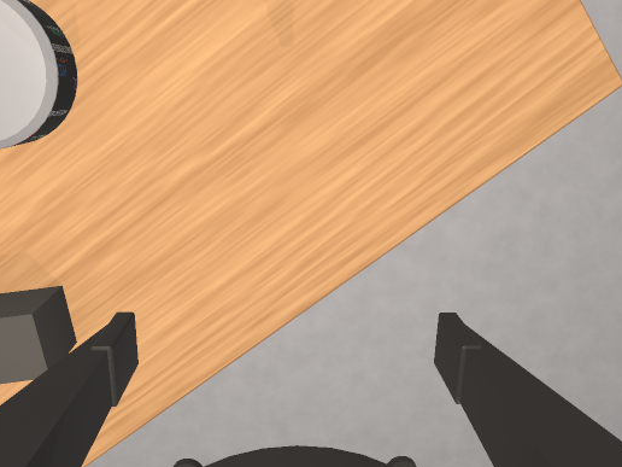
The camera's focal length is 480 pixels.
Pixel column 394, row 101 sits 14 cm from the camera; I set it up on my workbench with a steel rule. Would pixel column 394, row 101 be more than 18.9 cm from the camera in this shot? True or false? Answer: False
